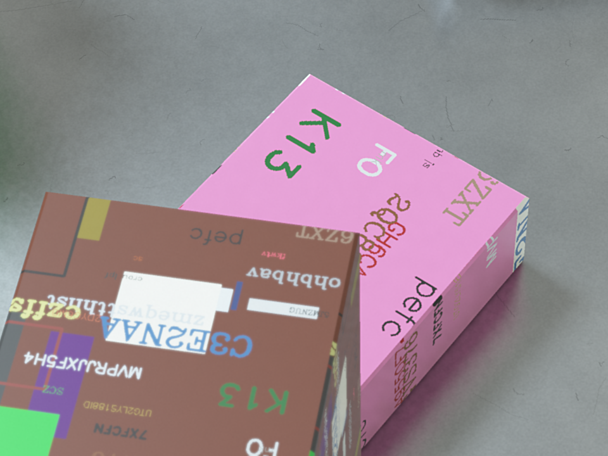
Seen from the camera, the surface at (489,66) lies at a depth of 70 centimeters.
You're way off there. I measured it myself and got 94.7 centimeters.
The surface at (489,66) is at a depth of 94.7 centimeters.
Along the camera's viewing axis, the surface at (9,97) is 94.3 centimeters out.
